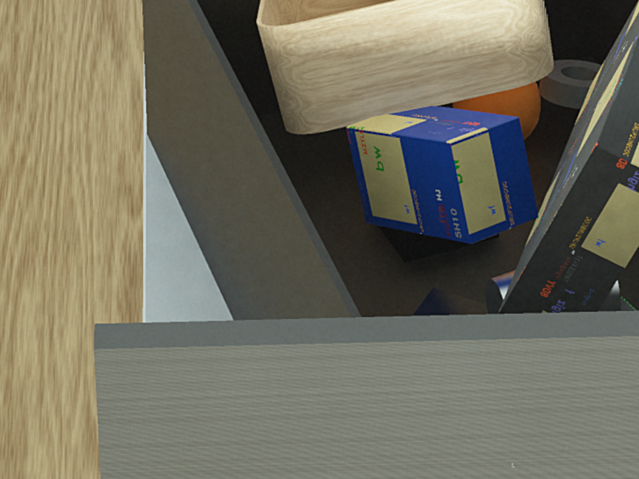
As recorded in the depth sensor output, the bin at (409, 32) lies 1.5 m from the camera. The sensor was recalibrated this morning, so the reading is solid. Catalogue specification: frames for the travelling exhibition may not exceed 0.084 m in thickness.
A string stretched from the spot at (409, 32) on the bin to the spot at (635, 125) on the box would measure 0.2 m.
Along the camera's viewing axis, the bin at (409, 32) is 1.5 m out.
